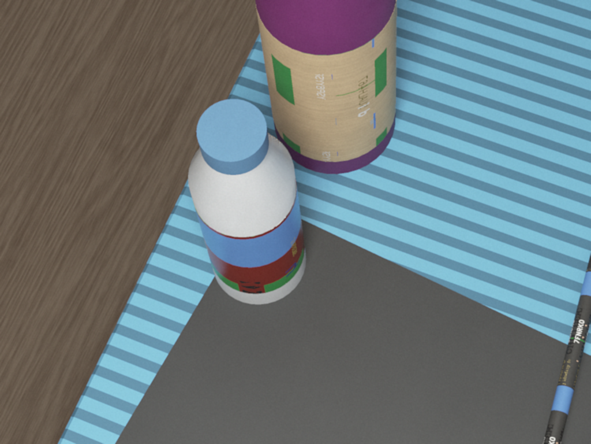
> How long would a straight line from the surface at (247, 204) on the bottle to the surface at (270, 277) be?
Roughly 7.9 centimeters
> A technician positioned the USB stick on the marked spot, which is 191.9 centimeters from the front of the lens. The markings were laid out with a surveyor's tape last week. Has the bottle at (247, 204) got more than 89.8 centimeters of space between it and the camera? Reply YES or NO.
NO
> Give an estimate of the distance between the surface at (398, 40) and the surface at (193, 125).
Roughly 104.4 centimeters
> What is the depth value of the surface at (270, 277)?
Roughly 71.5 centimeters
